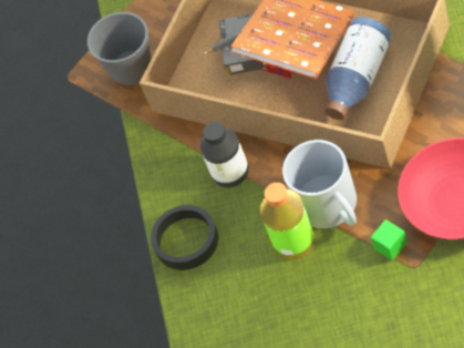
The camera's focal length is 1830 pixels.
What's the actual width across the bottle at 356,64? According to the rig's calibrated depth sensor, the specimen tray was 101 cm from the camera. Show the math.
Depth ≈ 264.8 cm
Edge pixels: (335, 60), (373, 77)
Apparent size = √((373 − 335)² + (77 − 60)²) = 42 px
Physical size = depth × apparent size / focal length = 264.8 × 42 / 1830 = 6.1 cm
